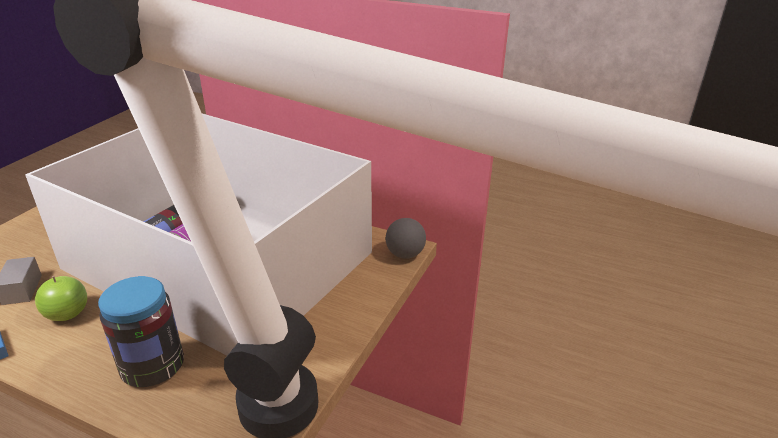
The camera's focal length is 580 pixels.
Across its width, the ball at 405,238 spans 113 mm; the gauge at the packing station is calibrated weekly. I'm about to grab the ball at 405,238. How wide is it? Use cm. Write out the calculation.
True span = 11.3 cm (from the question)
So the width is 11.3 cm.
